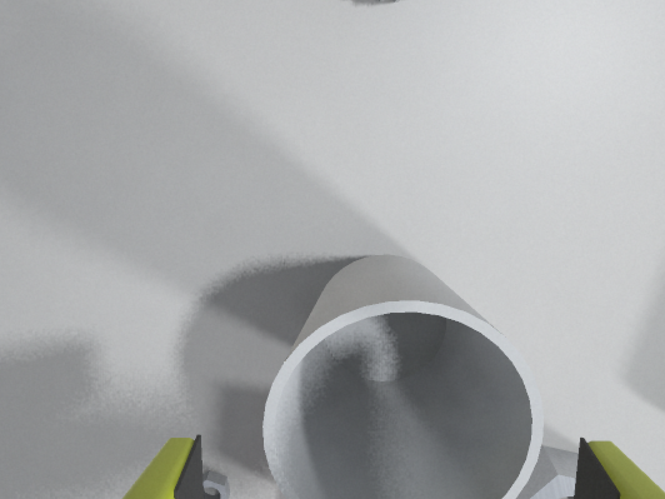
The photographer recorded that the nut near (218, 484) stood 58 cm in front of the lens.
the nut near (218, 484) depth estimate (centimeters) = 58
